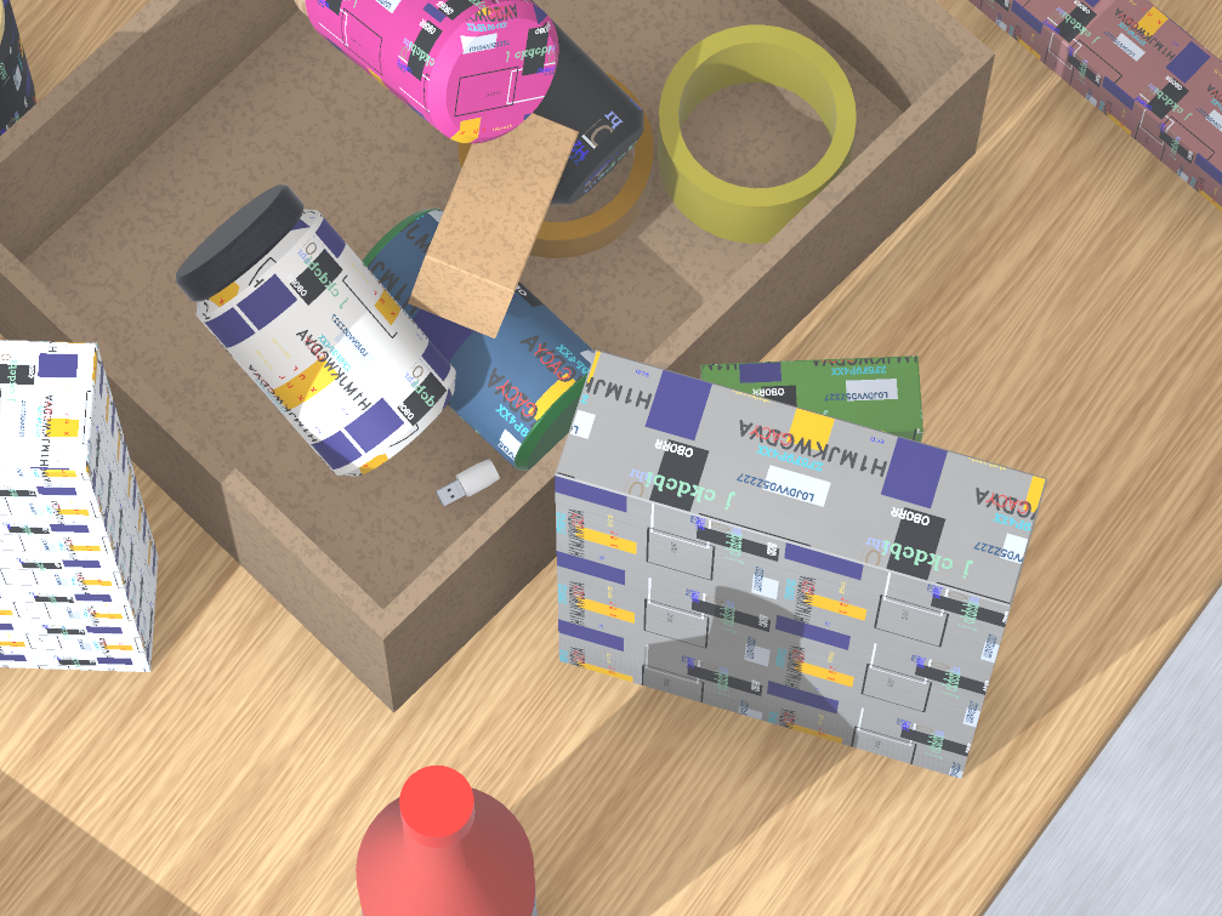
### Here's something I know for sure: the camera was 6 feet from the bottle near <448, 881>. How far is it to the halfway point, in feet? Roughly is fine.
3 feet.

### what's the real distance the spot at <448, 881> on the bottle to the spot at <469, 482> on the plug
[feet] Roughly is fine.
1 foot.

